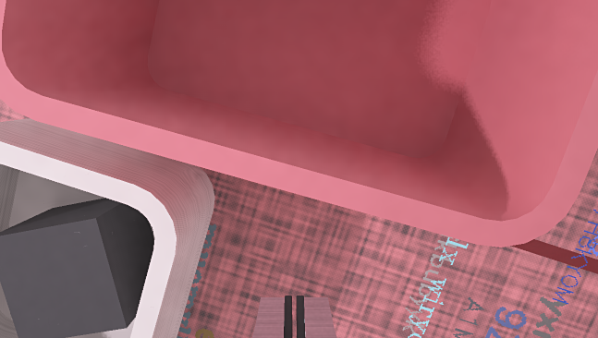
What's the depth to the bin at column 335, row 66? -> The bin at column 335, row 66 sits about 17.7 cm away.
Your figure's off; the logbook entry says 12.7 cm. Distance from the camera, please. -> 12.7 cm from the camera.
